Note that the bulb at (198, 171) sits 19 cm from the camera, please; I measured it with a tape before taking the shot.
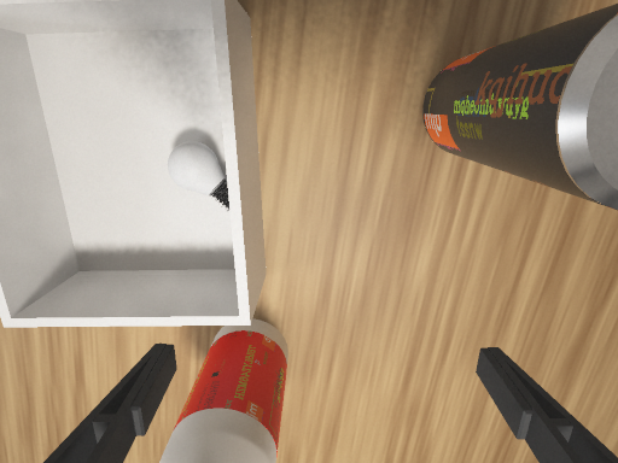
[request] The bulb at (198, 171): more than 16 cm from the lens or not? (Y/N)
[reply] Y
